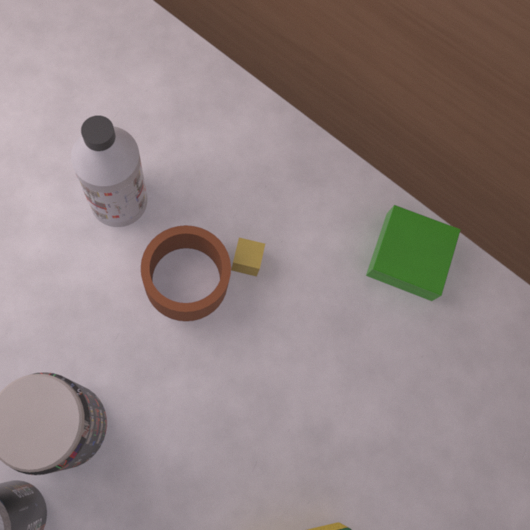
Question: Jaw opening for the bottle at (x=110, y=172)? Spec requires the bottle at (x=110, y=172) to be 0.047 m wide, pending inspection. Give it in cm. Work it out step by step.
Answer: Depth ≈ 54.0 cm
Edge pixels: (79, 183), (139, 158)
Apparent span = √((139 - 79)² + (183 - 158)²) = 65 px
Focal length ≈ 550 px
Real span = depth × apparent span / focal length = 54.0 × 65 / 550 = 6.4 cm
